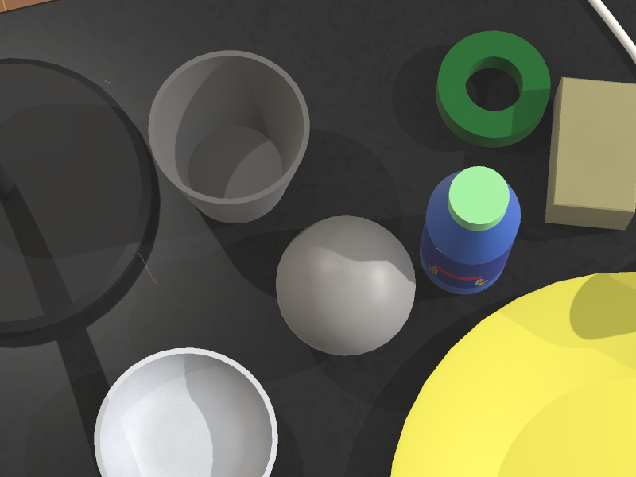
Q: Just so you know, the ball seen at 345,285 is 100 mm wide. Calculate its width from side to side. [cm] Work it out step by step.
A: Real size = 10.0 cm, as given
Answer: 10.0 cm
